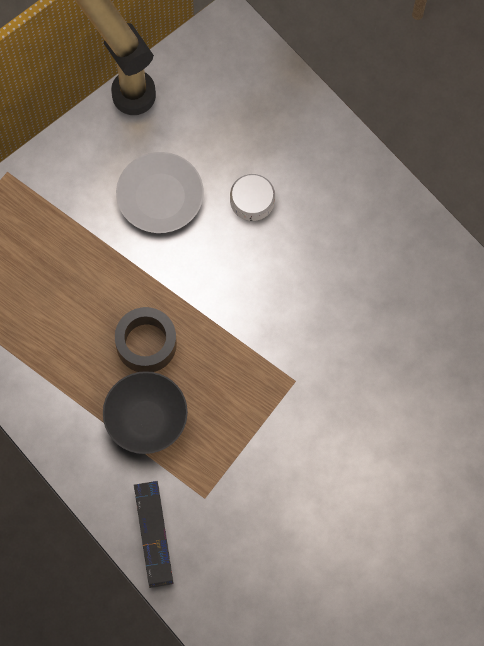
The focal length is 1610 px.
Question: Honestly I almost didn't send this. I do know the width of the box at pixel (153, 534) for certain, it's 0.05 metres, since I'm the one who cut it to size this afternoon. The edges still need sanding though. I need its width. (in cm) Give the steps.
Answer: True size ≈ 5.0 cm (from the question)
Answer: 5.0 cm
